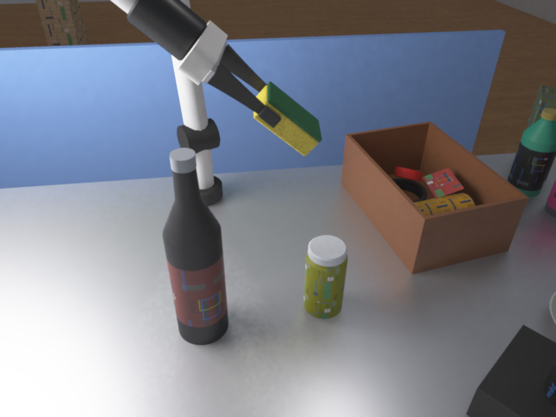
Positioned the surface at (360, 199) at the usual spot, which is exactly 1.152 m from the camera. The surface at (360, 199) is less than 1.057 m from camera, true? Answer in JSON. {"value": false}
